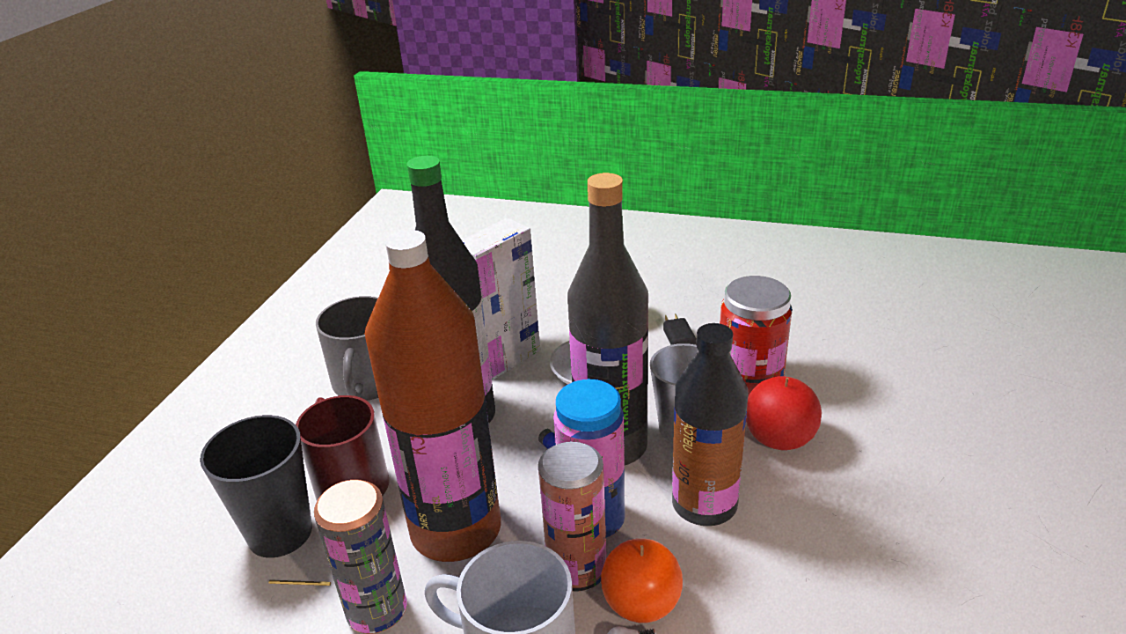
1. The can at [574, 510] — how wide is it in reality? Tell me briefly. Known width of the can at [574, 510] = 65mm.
65mm
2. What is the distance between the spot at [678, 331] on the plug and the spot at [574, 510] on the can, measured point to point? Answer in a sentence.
It comes to 507mm.
